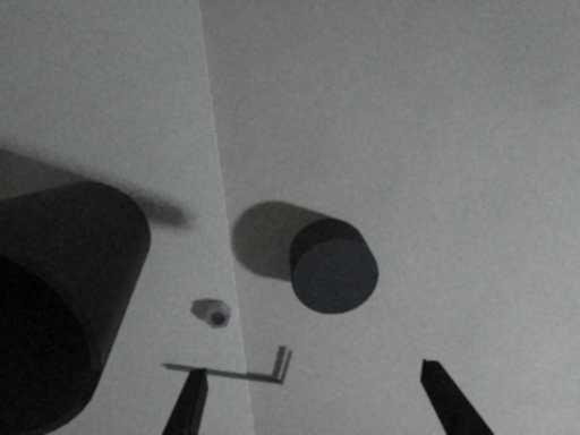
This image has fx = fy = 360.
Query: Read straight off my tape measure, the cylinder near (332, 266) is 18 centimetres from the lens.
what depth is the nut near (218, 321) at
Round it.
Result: 21 centimetres
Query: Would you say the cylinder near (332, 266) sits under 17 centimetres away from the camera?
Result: No
